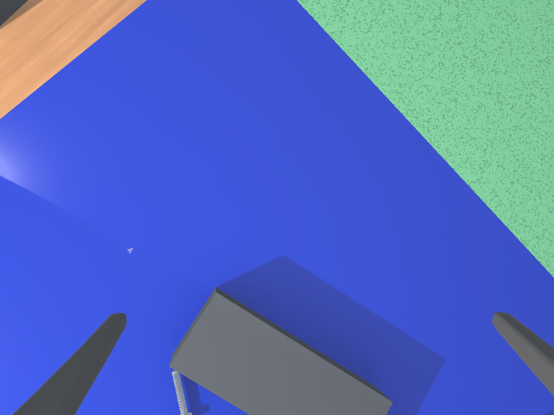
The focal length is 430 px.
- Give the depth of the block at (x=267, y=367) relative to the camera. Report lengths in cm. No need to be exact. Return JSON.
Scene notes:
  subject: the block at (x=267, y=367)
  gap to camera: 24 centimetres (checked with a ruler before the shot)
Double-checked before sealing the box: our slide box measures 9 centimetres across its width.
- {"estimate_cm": 24}
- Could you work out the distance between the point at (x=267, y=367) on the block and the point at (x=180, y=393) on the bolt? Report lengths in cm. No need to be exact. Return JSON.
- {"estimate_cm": 6}
